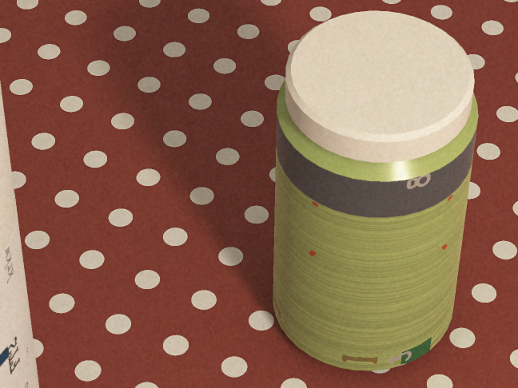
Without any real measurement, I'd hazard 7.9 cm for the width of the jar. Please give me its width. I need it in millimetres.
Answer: 76 millimeters
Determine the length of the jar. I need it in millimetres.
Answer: 154 millimeters
